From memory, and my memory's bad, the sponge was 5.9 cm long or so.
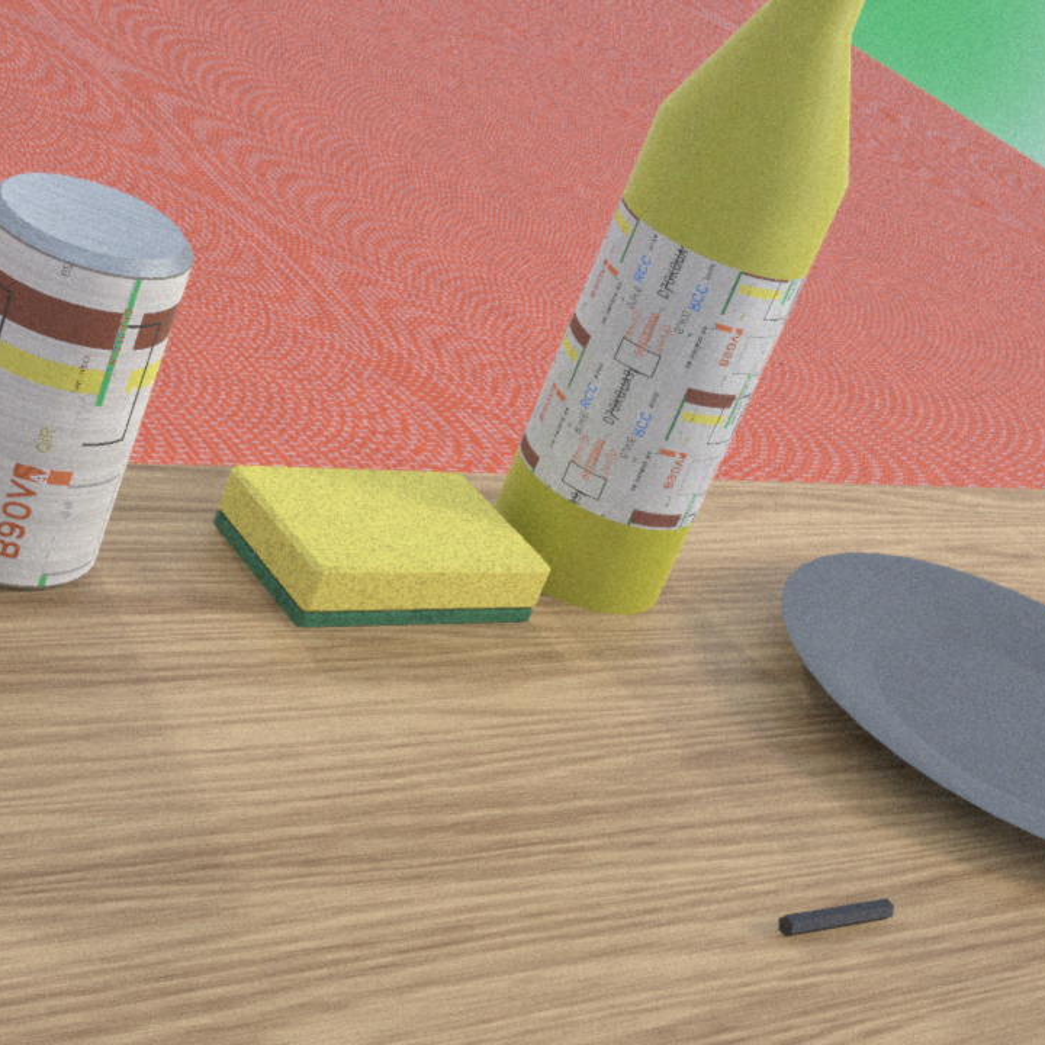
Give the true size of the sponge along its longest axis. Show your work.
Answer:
Distance from the camera ≈ 78.2 cm
Opposite edges: (232, 545), (539, 555)
Size in the image = √((539 - 232)² + (555 - 545)²) = 307 px
Focal length ≈ 2130 px
Actual size = distance from the camera × size in the image / focal length = 78.2 × 307 / 2130 = 11.3 cm
